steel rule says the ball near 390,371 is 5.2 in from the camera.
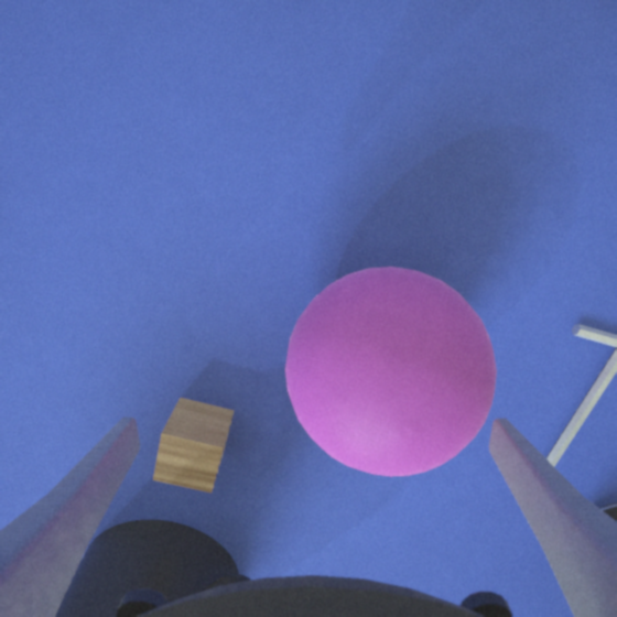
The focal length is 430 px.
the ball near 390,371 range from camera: 5.2 in
